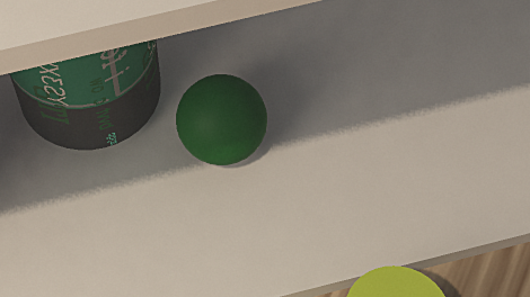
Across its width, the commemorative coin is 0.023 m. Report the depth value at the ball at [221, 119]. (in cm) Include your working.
Actual size ≈ 3.8 cm
Opposite edges: (176, 119), (266, 119)
Apparent size = 266 − 176 = 90 px
Focal length ≈ 1070 px
Depth = focal length × actual size ÷ apparent size = 1070 × 3.8 ÷ 90 = 45.2 cm
